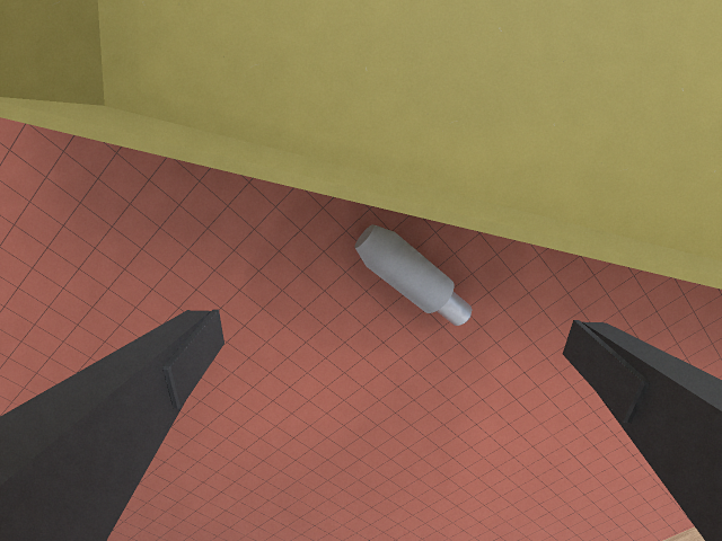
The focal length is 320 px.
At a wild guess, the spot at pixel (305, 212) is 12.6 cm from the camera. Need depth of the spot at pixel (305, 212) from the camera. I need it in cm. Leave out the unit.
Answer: 10.8
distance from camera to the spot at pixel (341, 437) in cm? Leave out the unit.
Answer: 15.3
